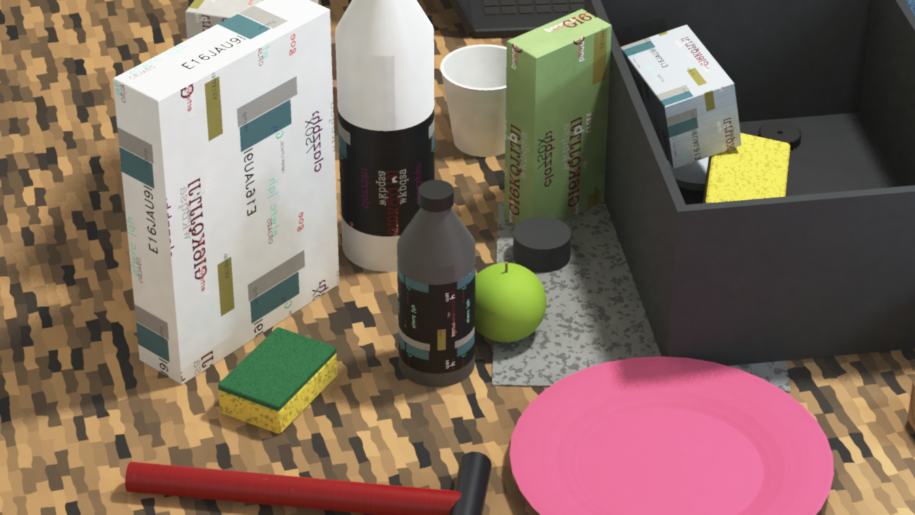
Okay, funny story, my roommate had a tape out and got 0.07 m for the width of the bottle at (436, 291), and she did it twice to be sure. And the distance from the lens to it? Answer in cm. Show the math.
Physical size ≈ 7.0 cm (as stated)
Edge pixels: (397, 283), (474, 283)
Size in pixels = 474 - 397 = 77 px
Focal length ≈ 2360 px
Distance = focal length * physical size / size in pixels = 2360 * 7.0 / 77 = 214.5 cm
